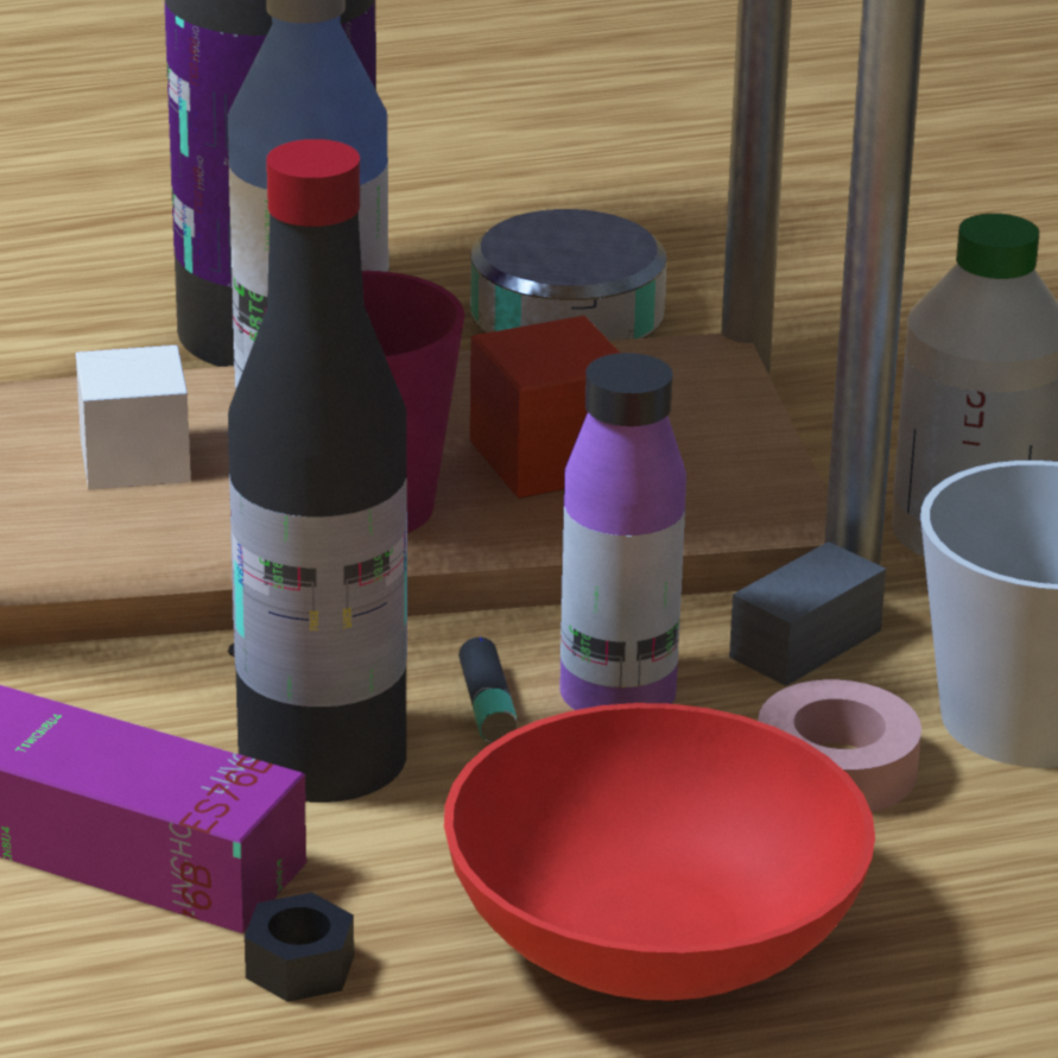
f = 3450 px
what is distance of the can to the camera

about 1477 mm

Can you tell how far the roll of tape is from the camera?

about 1221 mm

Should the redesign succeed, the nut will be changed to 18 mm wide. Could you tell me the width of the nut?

about 35 mm

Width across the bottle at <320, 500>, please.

about 59 mm

